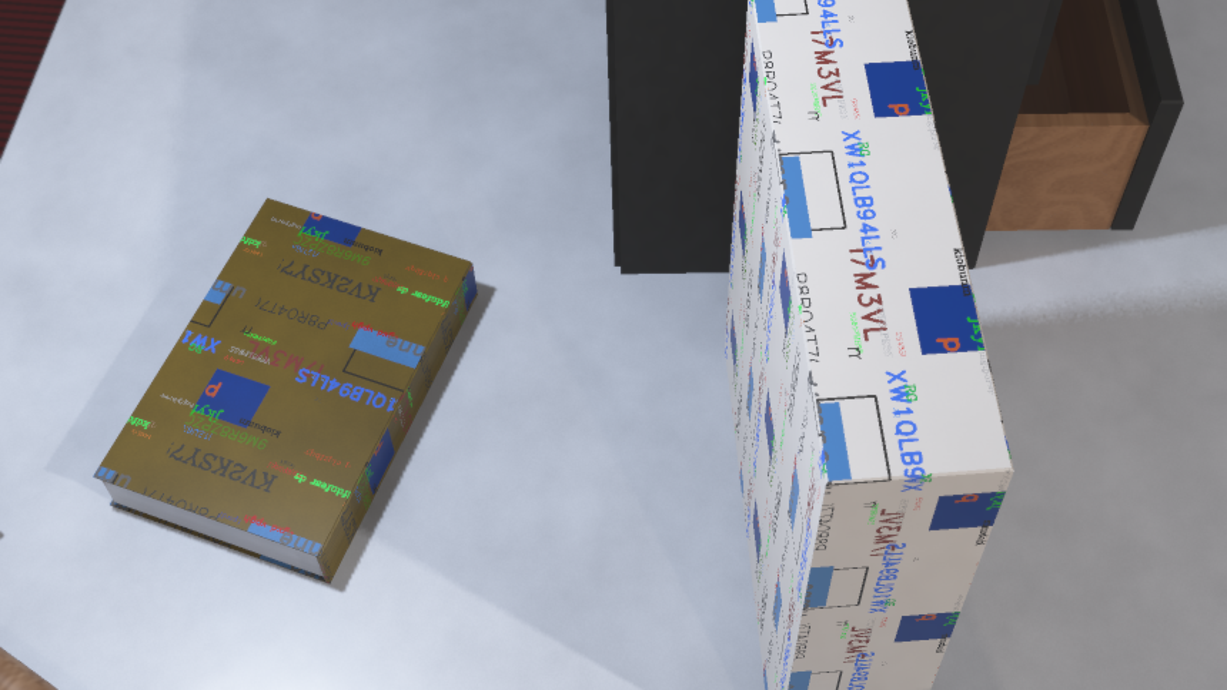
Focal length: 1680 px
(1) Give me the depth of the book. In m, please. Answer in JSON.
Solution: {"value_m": 0.816}
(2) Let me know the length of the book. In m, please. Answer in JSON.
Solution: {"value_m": 0.174}
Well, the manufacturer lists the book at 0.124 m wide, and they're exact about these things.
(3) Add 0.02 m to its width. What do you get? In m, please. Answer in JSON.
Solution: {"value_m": 0.144}
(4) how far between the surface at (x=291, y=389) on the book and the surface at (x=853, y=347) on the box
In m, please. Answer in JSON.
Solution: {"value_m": 0.367}
